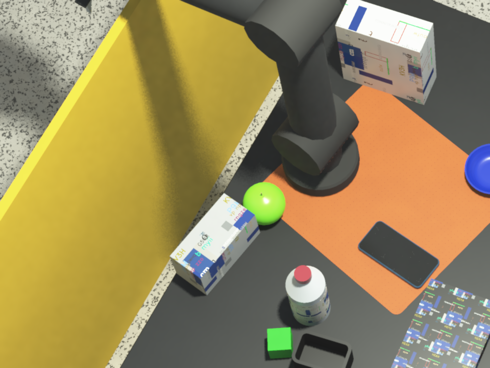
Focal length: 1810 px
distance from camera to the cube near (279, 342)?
Roughly 318 cm.

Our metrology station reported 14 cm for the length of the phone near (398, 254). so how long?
It's 14 cm long.

